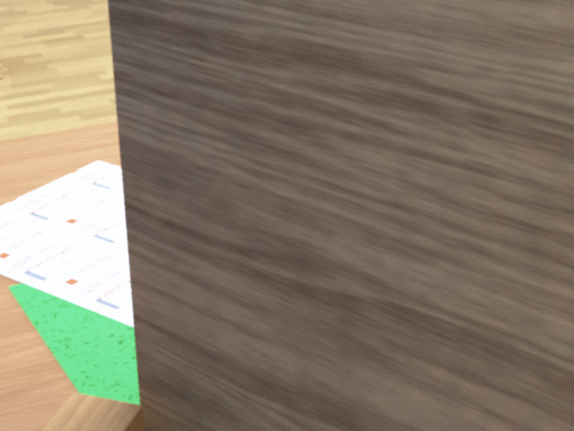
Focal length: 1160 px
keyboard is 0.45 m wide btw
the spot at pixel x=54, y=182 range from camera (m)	1.06
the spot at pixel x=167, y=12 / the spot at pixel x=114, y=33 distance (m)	0.04
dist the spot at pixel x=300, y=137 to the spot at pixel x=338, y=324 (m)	0.09
